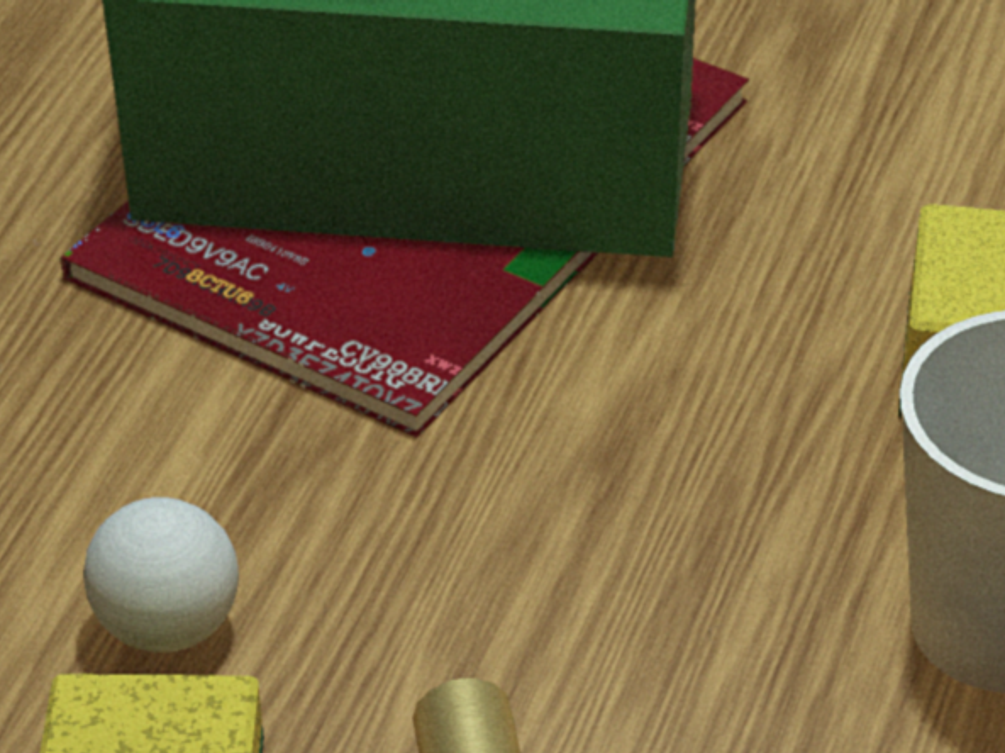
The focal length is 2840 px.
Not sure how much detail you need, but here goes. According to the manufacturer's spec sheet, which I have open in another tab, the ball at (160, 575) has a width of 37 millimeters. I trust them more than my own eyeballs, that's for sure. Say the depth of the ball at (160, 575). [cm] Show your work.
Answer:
Actual span = 3.7 cm (your figure)
Endpoints: (92, 609), (228, 541)
Apparent span = √((228 − 92)² + (609 − 541)²) = 152 px
Depth = focal length × actual span ÷ apparent span = 2840 × 3.7 ÷ 152 = 69.1 cm
